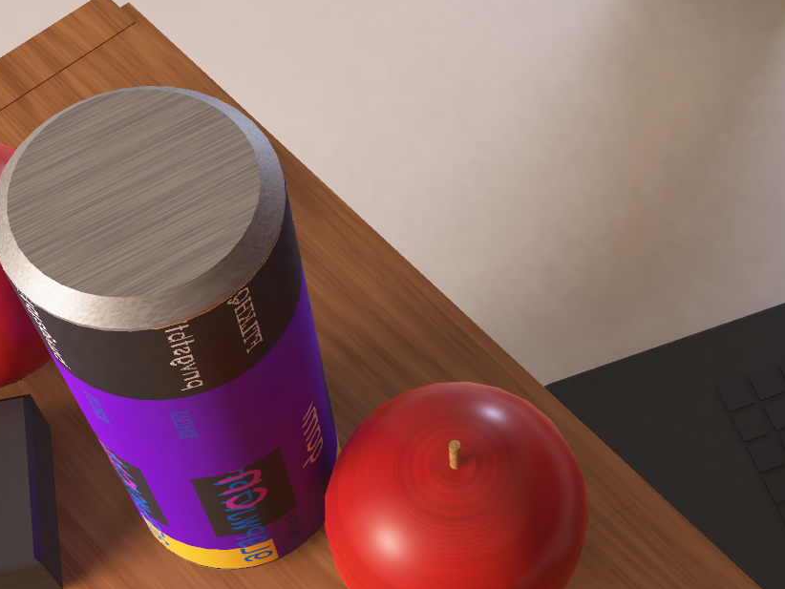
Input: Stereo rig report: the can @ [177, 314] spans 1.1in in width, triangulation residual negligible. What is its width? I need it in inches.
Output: 1.1in
